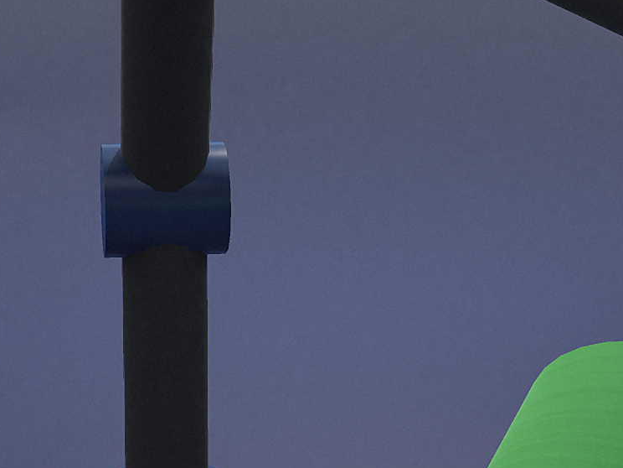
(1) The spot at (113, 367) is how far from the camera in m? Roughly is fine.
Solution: The range from the camera to the spot at (113, 367) is 1.07 meters.
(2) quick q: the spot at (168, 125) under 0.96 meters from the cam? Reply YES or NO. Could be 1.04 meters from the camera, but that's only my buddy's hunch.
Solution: YES
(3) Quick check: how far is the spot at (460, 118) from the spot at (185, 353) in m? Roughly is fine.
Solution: As the crow flies, the spot at (460, 118) to the spot at (185, 353) is 1.26 meters.
